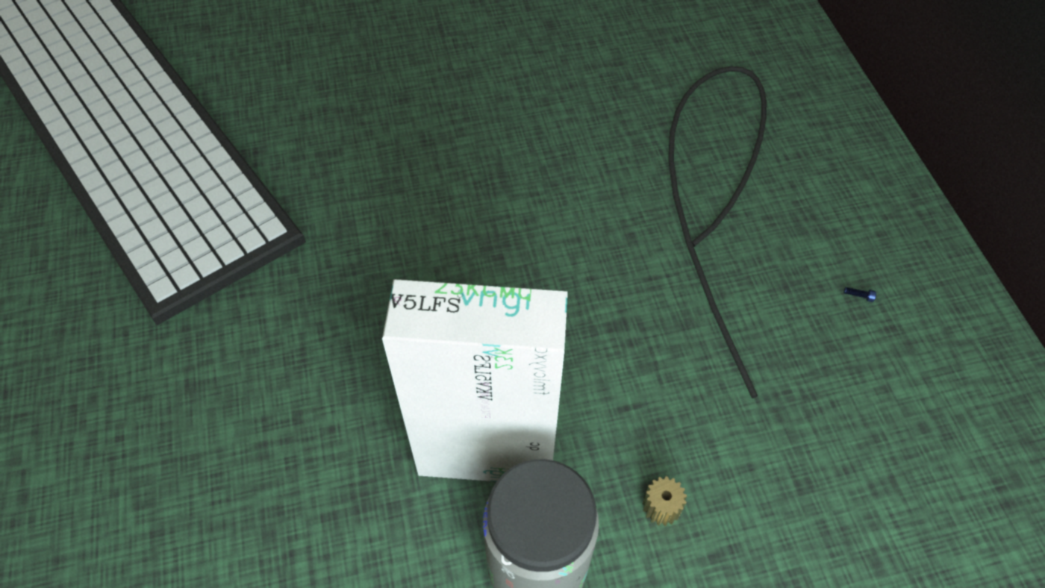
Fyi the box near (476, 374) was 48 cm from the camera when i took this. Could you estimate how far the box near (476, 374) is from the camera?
48 cm
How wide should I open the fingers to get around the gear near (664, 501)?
about 2.7 cm
